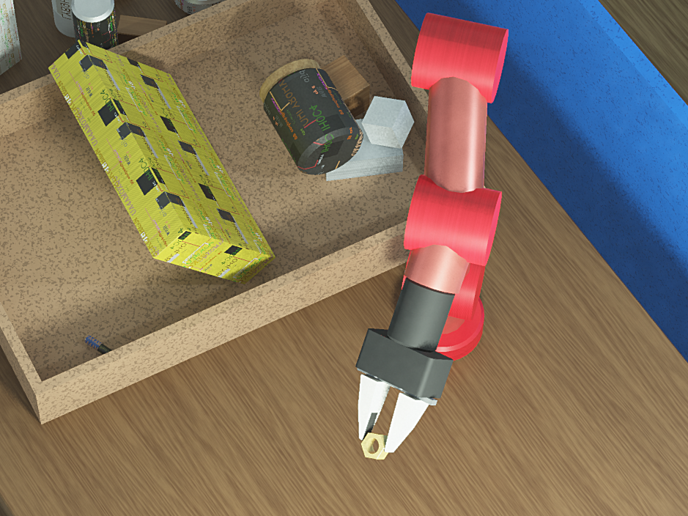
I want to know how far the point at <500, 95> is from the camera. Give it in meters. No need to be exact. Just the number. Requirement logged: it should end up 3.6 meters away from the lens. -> 4.1
